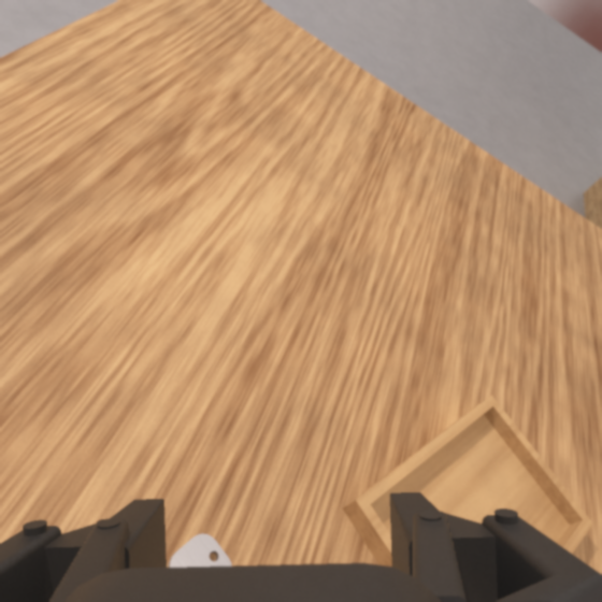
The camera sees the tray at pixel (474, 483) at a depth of 12 in.
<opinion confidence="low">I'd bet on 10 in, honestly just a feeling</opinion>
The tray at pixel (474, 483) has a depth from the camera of 12 in.
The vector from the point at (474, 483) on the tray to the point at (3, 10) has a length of 61 in.
